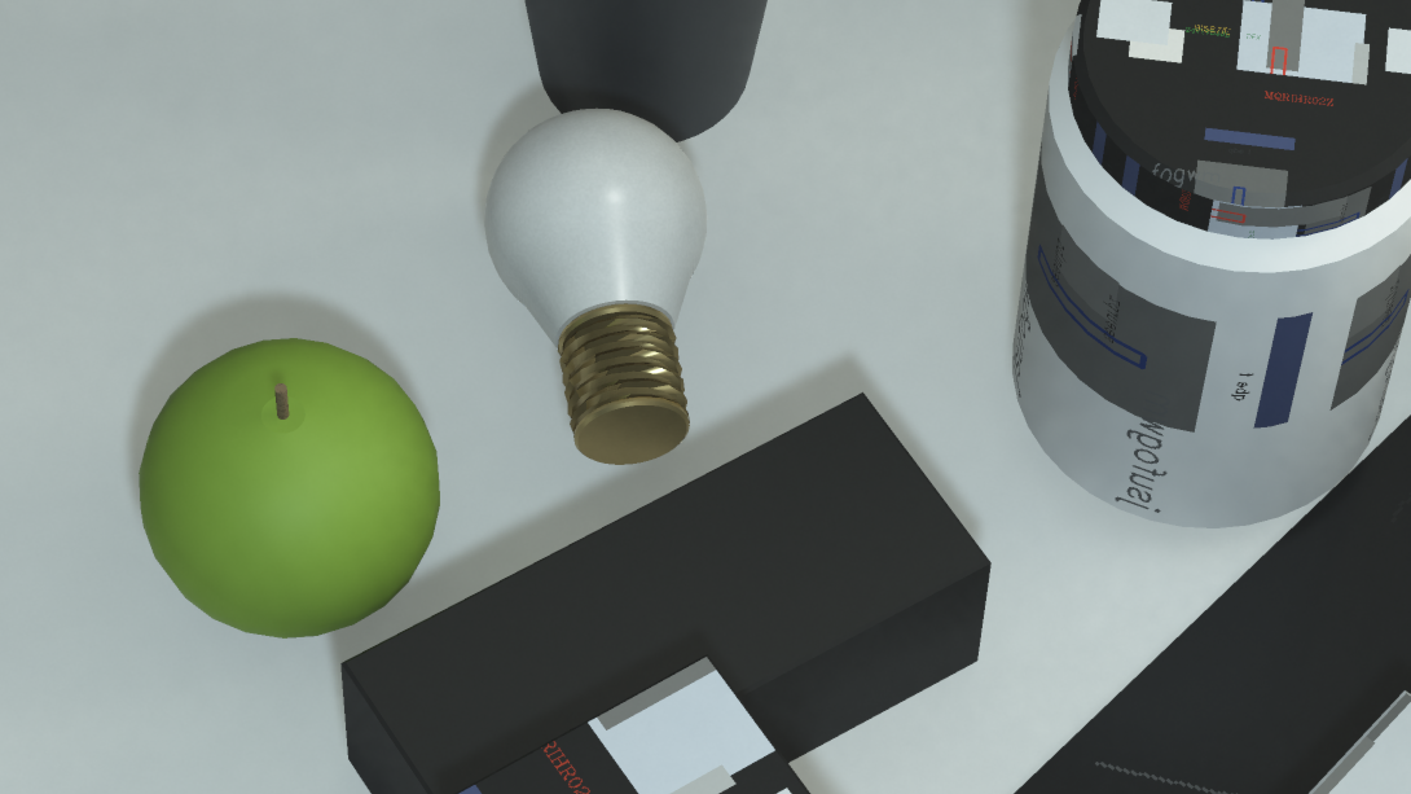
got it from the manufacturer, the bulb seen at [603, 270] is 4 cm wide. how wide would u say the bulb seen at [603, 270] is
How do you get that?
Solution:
Actual size = 4.0 cm (your figure)
There's nothing to calculate: the width is 4.0 cm.
